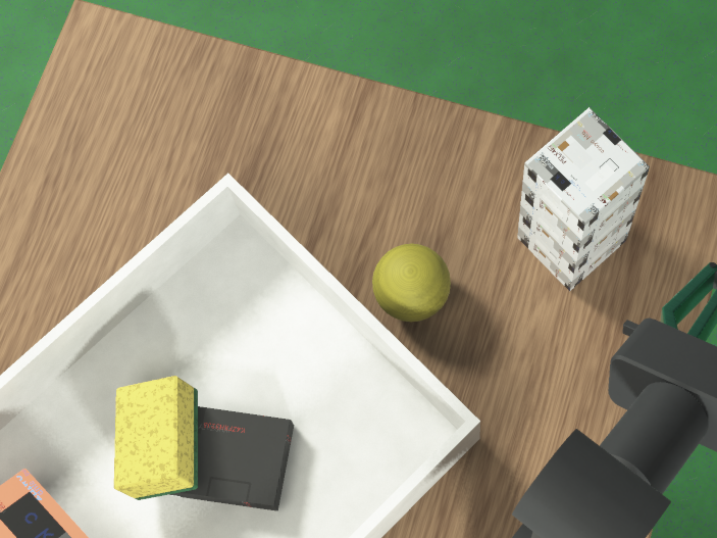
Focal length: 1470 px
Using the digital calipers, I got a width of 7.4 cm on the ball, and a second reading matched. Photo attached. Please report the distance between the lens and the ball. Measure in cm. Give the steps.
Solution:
Physical size: about 7.4 cm (given)
Edges: (372, 282), (450, 282)
Size in pixels = 450 - 372 = 78 px
Distance = focal length * physical size / size in pixels = 1470 * 7.4 / 78 = 139.5 cm
